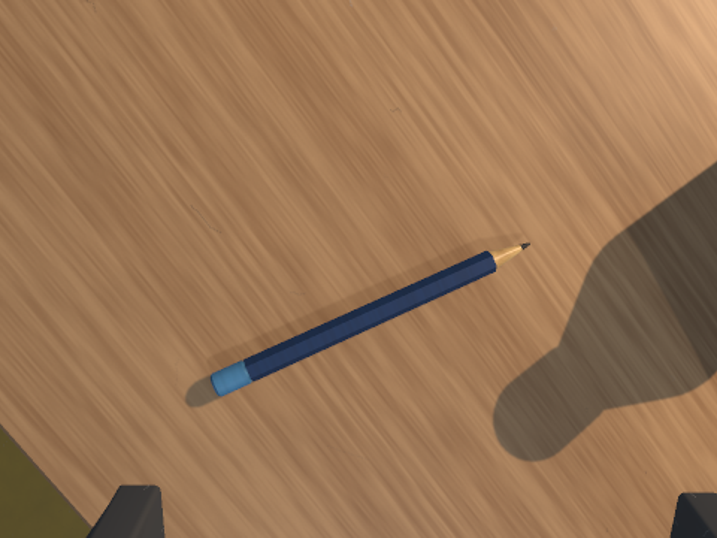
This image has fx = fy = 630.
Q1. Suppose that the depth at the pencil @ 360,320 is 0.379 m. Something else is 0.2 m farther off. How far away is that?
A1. 0.579 m.

